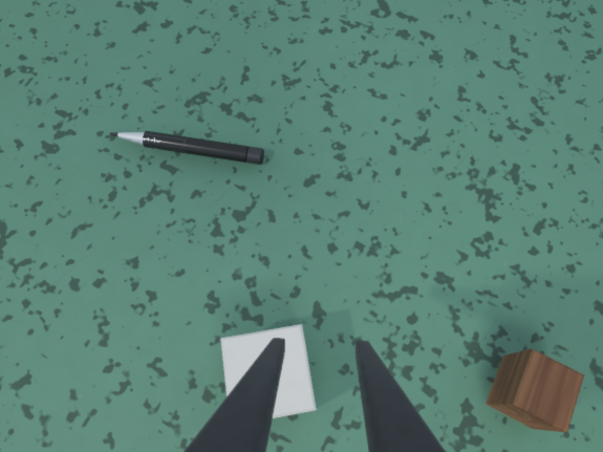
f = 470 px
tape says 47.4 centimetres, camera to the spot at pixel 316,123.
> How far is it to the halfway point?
23.7 centimetres
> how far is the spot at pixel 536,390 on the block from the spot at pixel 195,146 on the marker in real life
~35.1 centimetres
